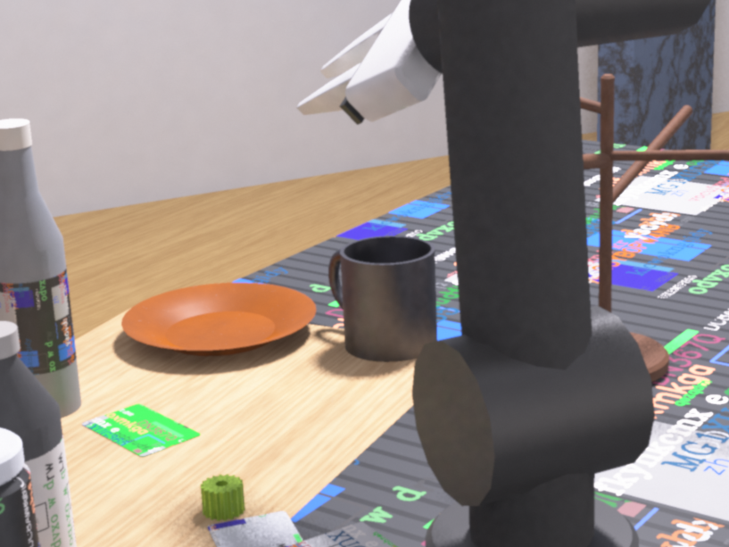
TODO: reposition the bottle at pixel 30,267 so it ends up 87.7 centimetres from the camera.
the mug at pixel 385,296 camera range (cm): 123.3
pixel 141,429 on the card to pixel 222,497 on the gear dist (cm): 17
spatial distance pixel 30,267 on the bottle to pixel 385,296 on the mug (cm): 29.1
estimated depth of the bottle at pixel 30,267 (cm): 112.5
